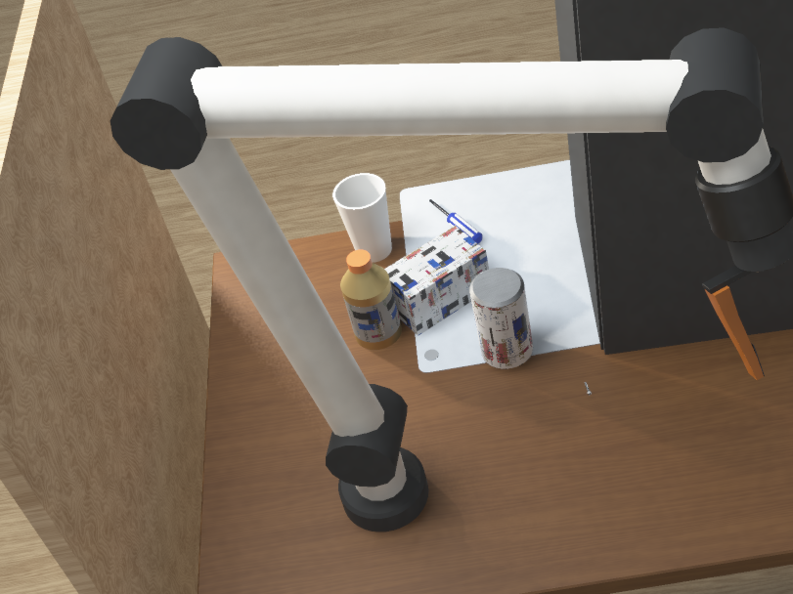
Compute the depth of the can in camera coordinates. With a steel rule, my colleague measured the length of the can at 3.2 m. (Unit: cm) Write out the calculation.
3.2 m can't be right, so I'll go by the picture.
True size ~ 13.0 cm
Edge pixels: (493, 268), (510, 367)
Size in pixels = sqrt((510 - 493)**2 + (367 - 268)**2) = 100 px
Focal length ~ 1250 px
Distance from the camera = focal length * true size / size in pixels = 1250 * 13.0 / 100 = 162.5 cm
